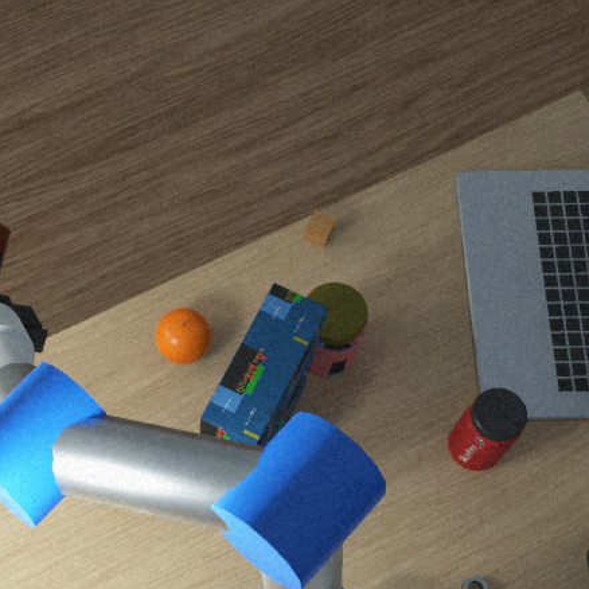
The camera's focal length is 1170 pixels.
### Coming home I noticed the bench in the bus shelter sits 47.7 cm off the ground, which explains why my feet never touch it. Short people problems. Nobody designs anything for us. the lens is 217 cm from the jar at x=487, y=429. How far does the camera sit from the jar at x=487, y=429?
That's 217 cm.

